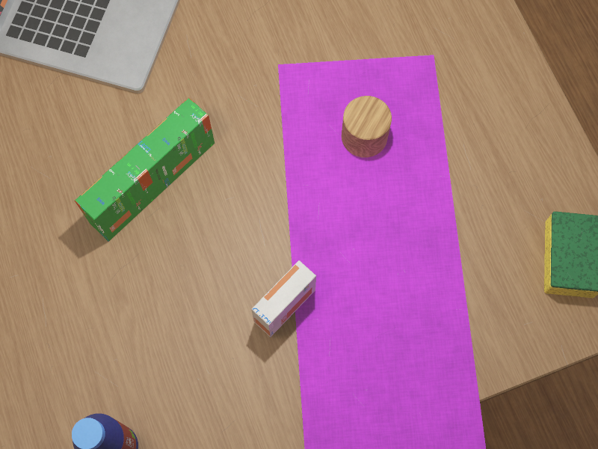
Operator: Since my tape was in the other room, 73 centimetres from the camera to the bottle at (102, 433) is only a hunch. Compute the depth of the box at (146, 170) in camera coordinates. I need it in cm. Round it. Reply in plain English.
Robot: Roughly 104 centimetres.
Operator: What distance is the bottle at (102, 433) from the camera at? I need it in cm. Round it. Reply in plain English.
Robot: Around 88 centimetres.
